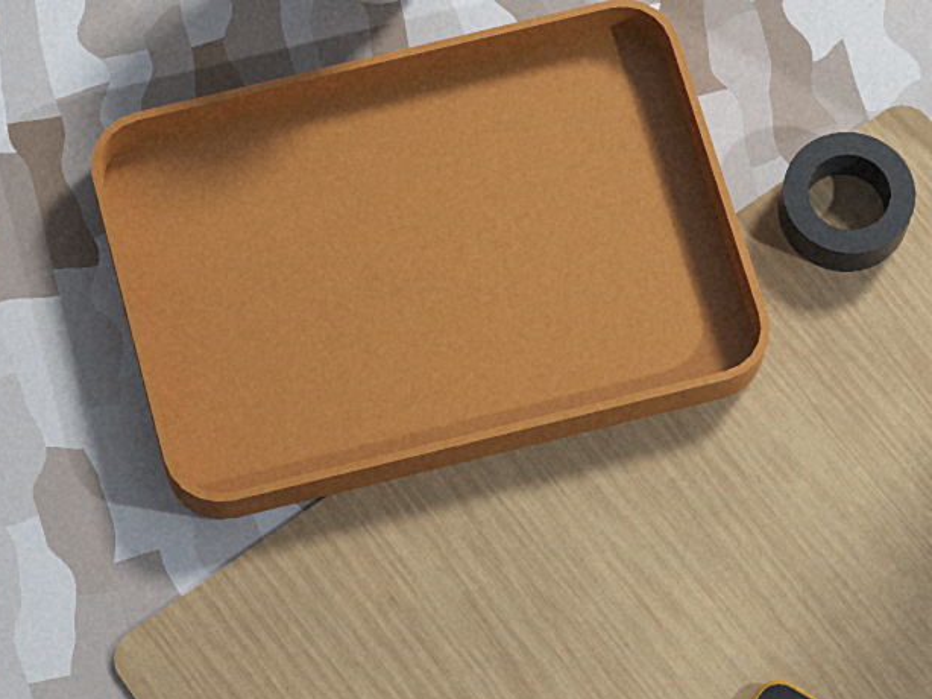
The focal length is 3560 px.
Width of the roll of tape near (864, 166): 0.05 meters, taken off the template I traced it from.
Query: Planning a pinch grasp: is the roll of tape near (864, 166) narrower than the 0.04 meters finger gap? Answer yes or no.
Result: no
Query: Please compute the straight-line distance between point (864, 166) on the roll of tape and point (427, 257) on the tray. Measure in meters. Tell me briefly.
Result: Straight line: 0.17 meters.
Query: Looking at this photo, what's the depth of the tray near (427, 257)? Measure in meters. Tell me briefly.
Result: It's 1.39 meters away.
